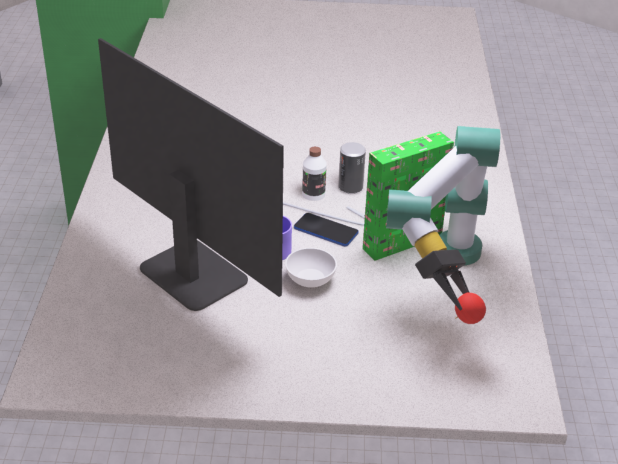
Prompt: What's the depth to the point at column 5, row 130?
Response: 4.59m

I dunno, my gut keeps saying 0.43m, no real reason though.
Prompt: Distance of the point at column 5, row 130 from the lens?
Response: 4.59m

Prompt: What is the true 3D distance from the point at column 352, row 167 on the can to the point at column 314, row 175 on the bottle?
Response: 0.1m

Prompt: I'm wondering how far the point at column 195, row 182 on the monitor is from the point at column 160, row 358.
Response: 0.38m

